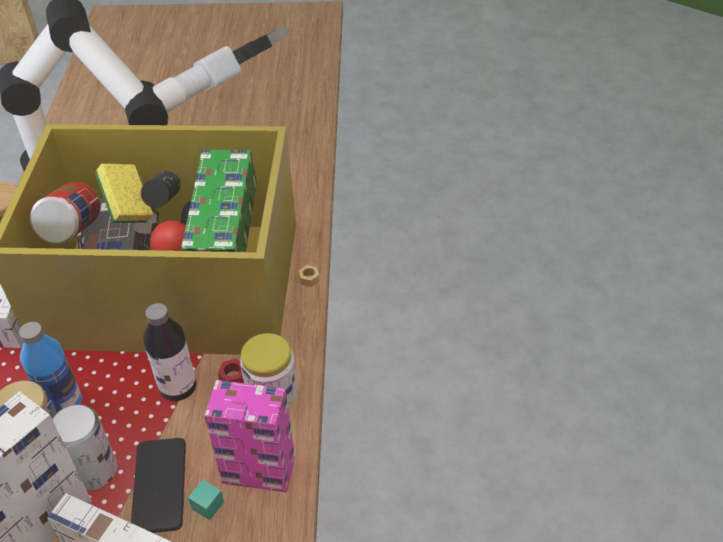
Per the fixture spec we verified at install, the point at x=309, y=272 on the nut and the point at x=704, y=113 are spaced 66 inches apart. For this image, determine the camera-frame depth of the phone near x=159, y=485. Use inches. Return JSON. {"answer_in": 44.6}
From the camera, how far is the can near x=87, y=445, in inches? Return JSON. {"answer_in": 42.1}
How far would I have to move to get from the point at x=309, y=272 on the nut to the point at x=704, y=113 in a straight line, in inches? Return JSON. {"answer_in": 66}
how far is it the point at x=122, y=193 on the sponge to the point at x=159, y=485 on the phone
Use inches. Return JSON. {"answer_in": 16.1}
